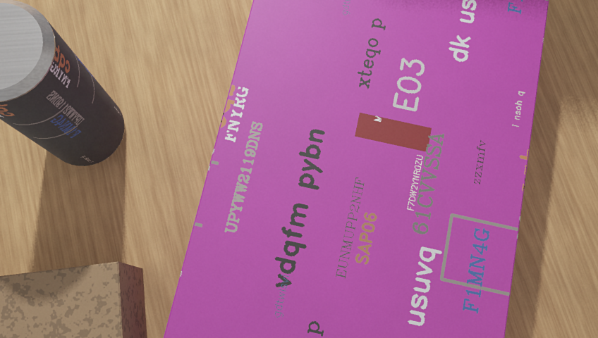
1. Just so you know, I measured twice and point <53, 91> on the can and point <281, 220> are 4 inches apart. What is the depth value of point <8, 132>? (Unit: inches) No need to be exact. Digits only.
12
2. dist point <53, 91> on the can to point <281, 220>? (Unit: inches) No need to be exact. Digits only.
4
